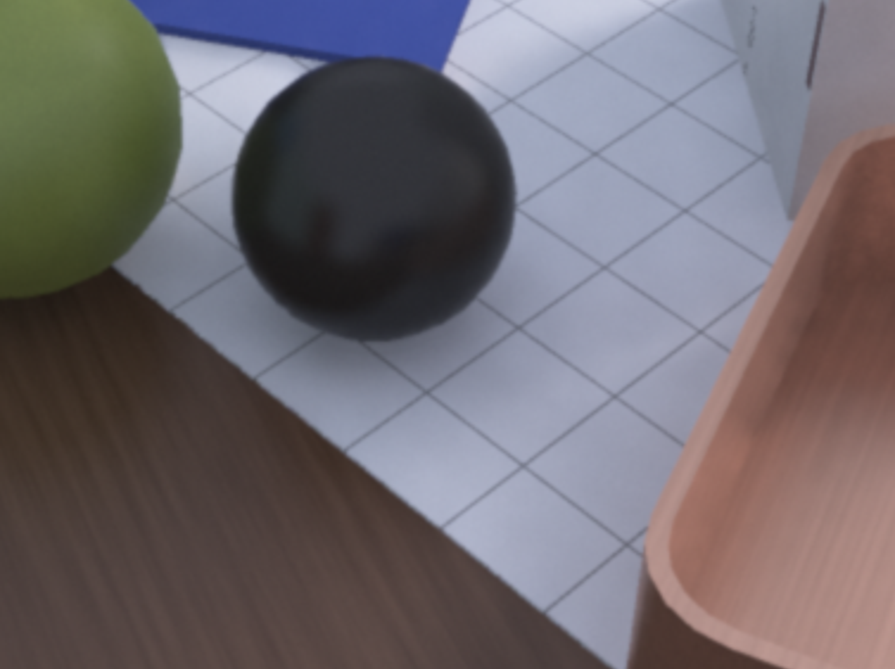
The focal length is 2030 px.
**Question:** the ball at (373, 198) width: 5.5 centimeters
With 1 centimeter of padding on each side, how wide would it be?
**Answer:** 7.5 centimeters

